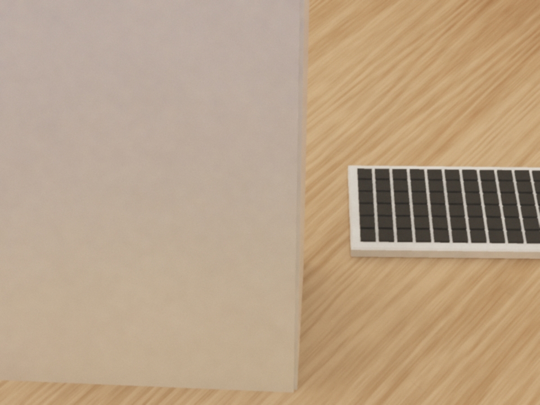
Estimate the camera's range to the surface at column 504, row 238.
138 centimeters

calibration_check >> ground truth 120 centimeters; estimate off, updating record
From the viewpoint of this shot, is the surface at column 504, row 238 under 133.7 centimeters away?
yes

